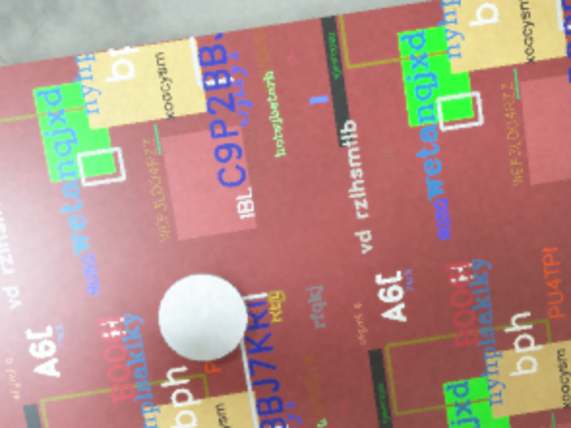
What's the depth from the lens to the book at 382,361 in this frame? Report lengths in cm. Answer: ~17.5 cm
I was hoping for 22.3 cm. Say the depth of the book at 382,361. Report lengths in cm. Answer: ~17.5 cm
